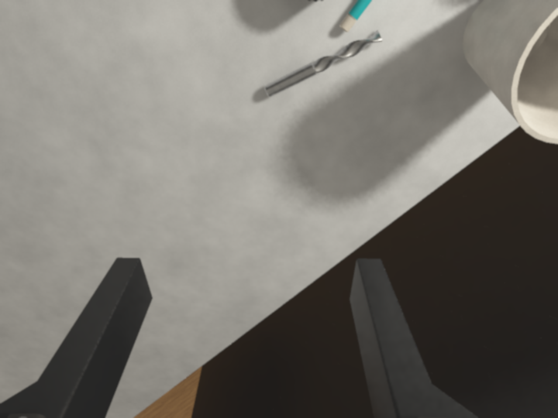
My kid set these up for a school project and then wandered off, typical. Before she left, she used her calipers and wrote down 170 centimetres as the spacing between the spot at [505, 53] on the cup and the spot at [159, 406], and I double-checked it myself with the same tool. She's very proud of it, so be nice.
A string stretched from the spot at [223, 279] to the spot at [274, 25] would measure 21.3 centimetres.
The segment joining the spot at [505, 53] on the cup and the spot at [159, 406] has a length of 170 centimetres.
